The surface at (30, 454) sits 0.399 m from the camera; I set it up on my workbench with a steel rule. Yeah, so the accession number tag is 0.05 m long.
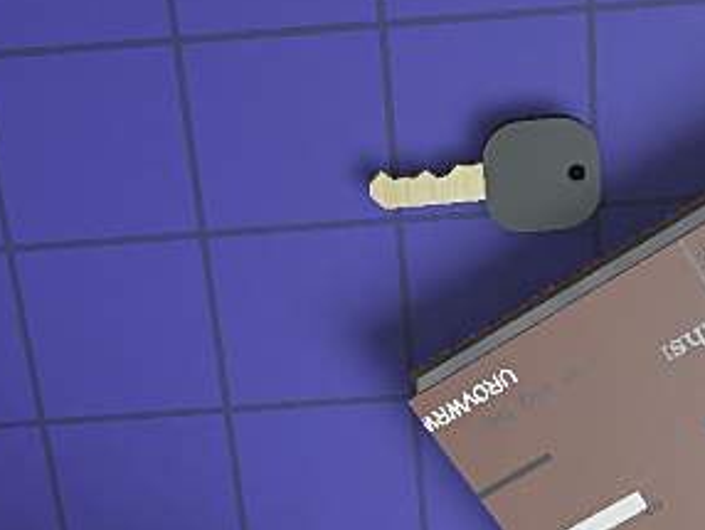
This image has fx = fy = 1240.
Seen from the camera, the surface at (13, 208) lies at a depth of 0.369 m.
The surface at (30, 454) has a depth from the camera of 0.399 m.
